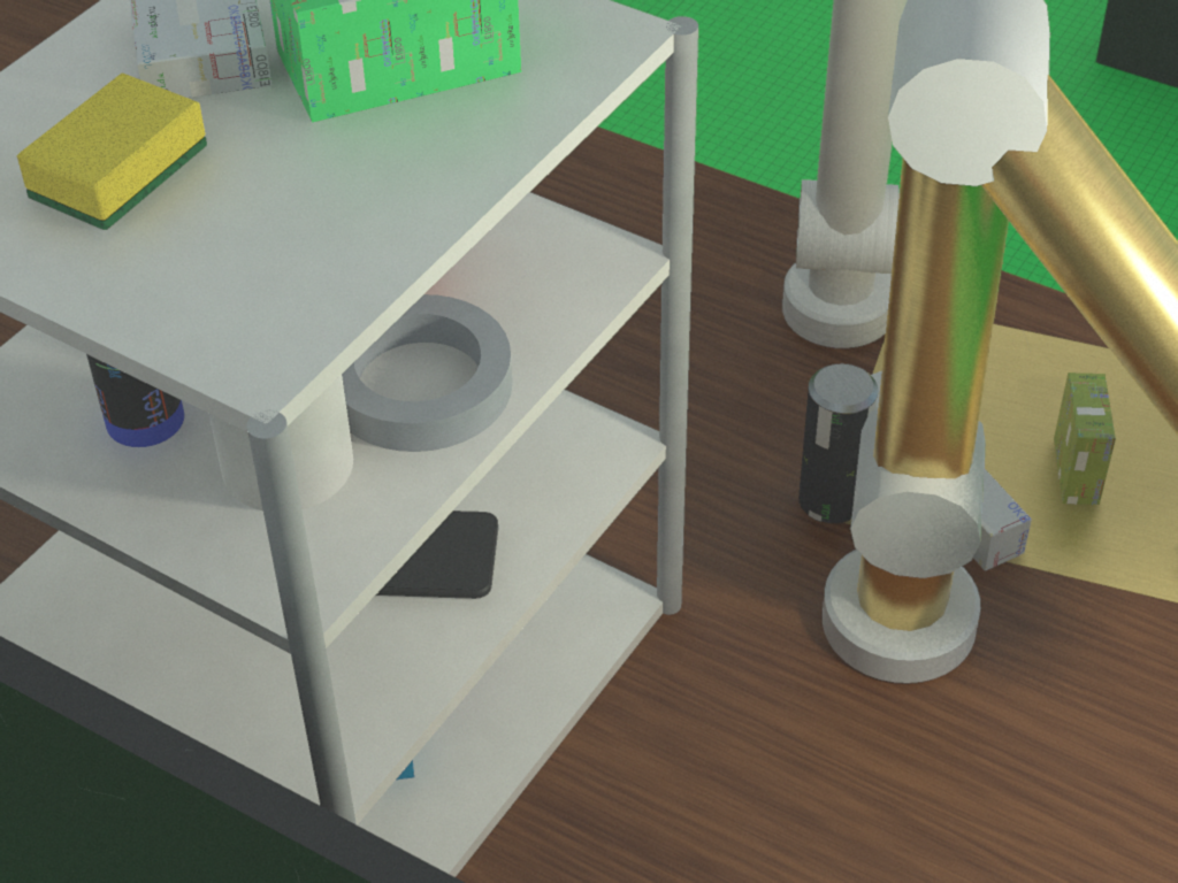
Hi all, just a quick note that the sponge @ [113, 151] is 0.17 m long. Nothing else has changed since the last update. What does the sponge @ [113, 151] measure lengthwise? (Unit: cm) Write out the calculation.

True span ~ 17.0 cm (from the question)
No estimate is needed, so the answer is 17.0 cm.
